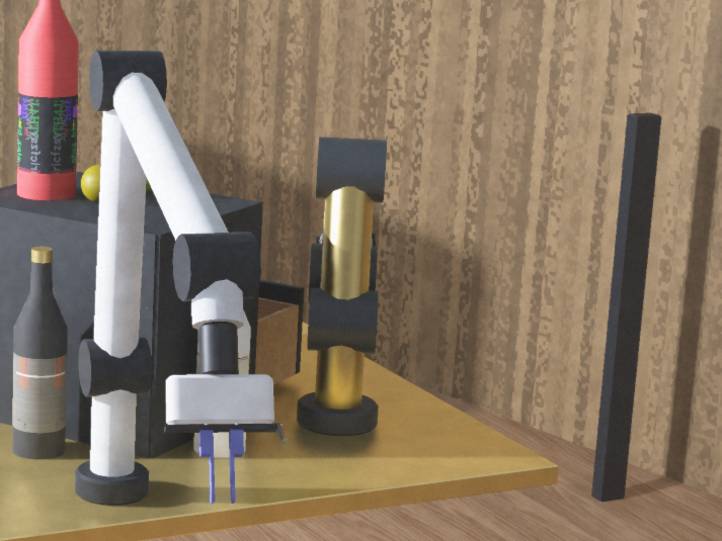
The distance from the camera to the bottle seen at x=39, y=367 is 2.9 metres.
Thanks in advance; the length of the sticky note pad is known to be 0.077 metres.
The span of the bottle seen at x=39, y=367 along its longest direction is 0.3 metres.
